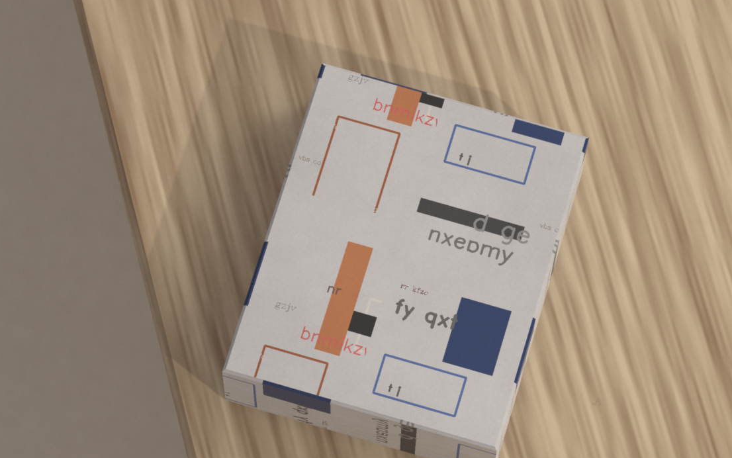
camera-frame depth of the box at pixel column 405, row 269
91.2 centimetres
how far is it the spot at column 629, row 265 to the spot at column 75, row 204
75.8 centimetres
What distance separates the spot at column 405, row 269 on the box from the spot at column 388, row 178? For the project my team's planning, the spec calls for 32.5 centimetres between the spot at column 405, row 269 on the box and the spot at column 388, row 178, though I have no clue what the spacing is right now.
2.6 centimetres
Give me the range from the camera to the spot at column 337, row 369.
90.3 centimetres
